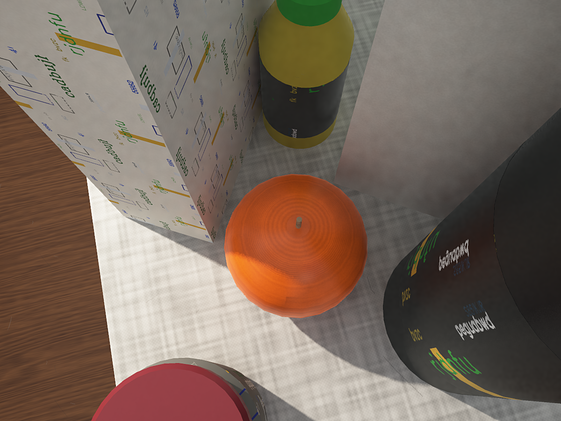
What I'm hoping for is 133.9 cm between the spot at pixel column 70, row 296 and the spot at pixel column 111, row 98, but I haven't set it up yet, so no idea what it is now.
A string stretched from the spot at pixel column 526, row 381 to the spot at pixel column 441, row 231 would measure 6.3 cm.
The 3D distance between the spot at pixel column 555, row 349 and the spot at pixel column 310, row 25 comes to 16.1 cm.
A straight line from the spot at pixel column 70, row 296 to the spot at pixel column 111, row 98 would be 103.3 cm long.
